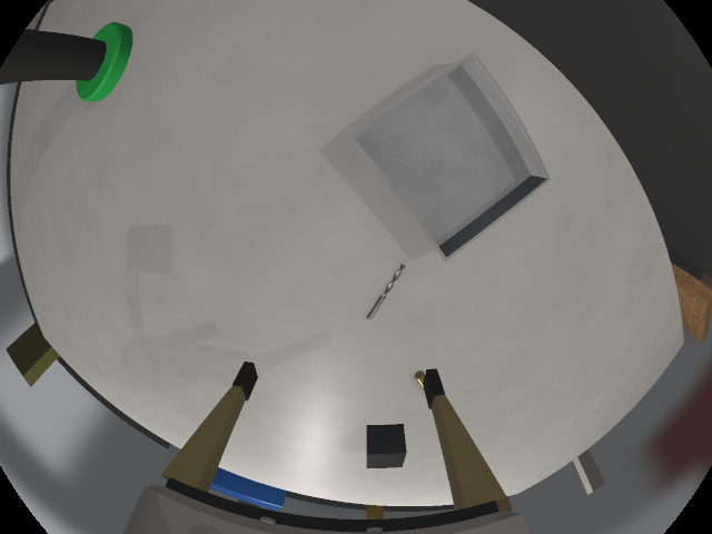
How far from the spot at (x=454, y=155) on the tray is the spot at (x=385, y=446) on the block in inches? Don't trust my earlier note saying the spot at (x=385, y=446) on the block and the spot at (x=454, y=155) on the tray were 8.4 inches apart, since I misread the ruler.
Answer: 12.5 inches
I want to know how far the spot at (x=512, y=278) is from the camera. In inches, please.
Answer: 7.8 inches
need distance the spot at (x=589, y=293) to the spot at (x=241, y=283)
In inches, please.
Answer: 14.4 inches
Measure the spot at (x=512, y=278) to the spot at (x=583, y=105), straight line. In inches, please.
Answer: 7.1 inches
